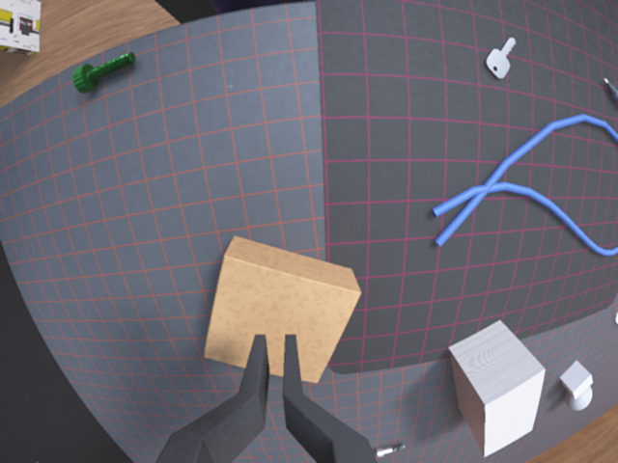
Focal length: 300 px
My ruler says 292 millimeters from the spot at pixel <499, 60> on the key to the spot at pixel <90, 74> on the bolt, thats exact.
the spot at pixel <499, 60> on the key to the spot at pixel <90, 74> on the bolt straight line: 292 millimeters
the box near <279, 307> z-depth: 185 millimeters
